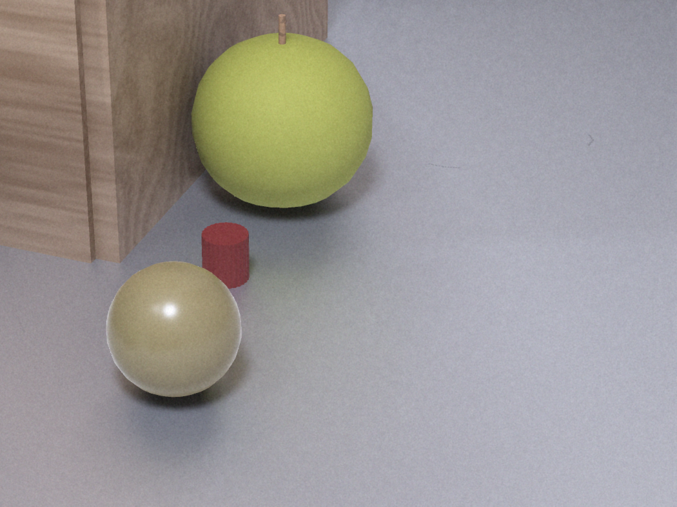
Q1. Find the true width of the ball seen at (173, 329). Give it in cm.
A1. 3.9

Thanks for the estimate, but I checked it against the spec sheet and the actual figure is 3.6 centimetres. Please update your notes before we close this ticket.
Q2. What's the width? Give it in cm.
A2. 3.6

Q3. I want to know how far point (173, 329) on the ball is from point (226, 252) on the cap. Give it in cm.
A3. 7

